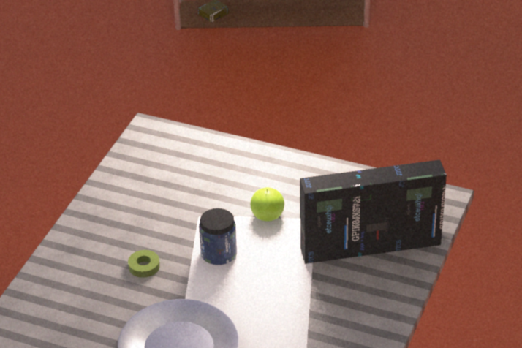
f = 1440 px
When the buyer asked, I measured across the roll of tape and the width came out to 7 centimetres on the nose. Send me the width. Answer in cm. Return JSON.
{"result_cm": 7}
